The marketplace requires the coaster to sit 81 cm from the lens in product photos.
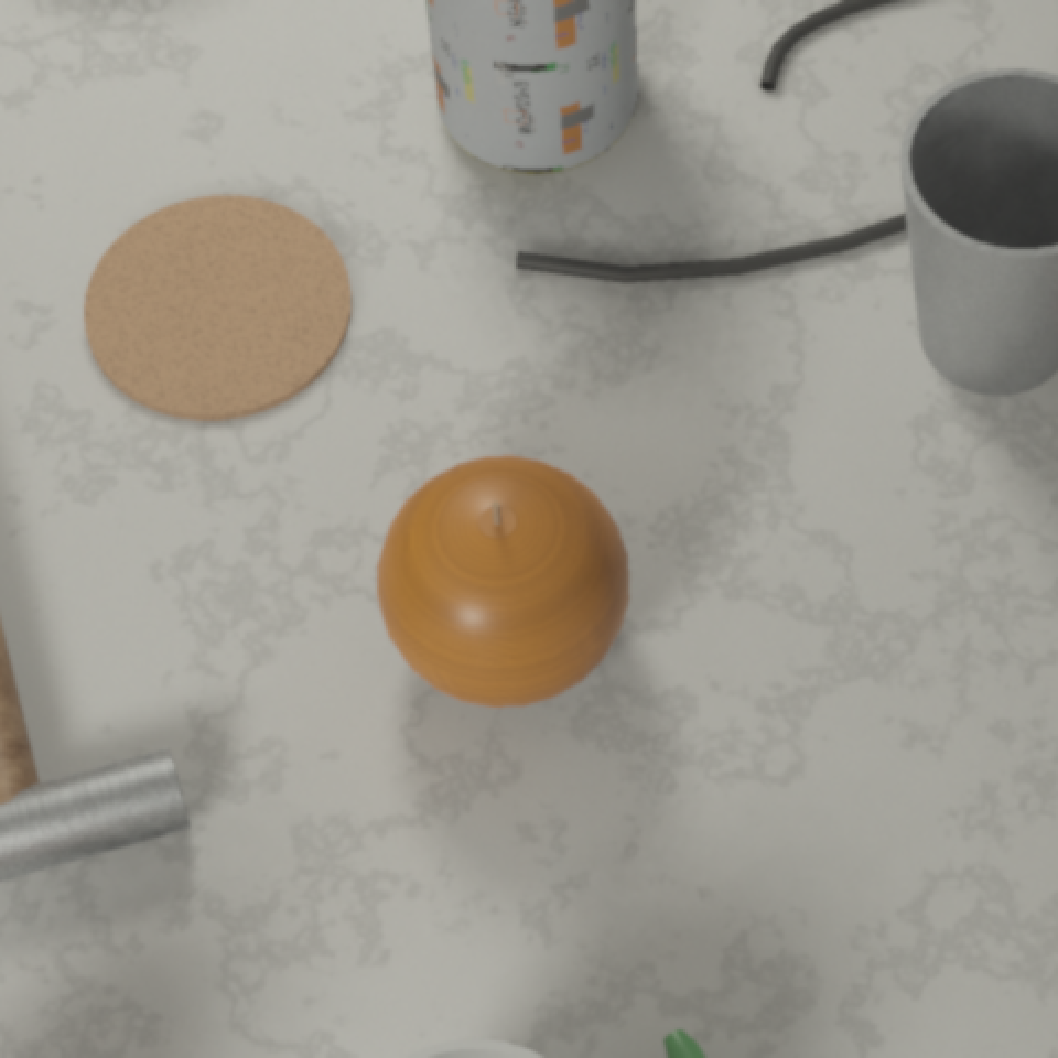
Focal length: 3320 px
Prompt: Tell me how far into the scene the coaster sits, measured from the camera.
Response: ~117.1 cm.

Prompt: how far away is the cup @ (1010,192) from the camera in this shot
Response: ~115 cm.

